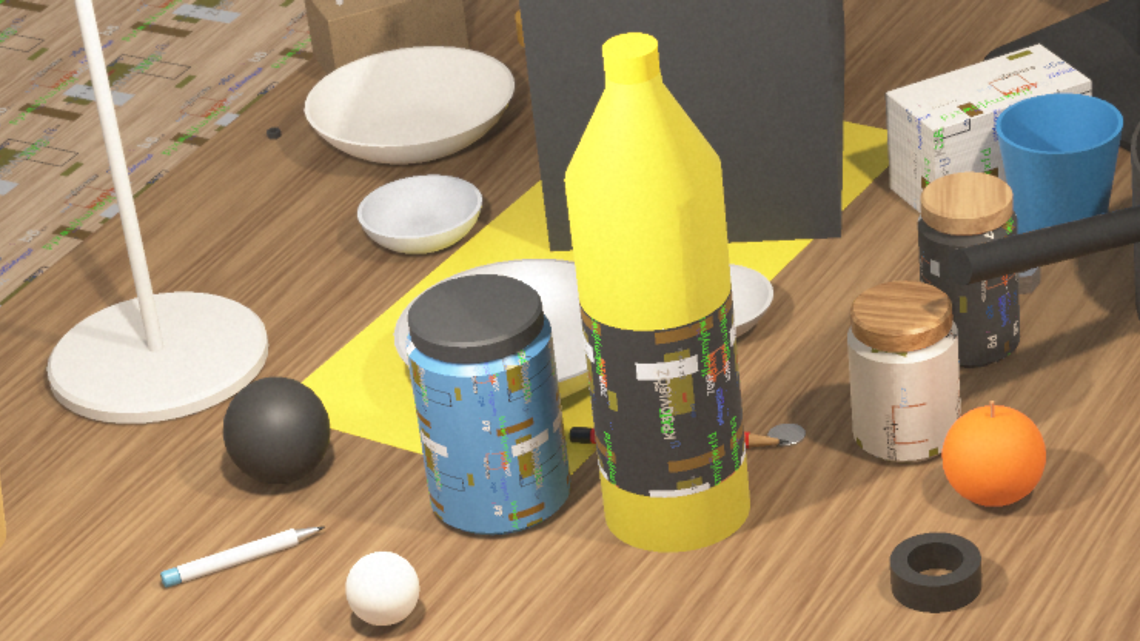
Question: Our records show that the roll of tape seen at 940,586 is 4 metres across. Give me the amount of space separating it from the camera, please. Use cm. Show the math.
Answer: 4 metres can't be right, so I'll go by the picture.
True size ≈ 5.0 cm
Opposite edges: (891, 572), (980, 572)
Size in pixels = 980 - 891 = 89 px
Focal length ≈ 3130 px
Depth = focal length × true size / size in pixels = 3130 × 5.0 / 89 = 175.8 cm
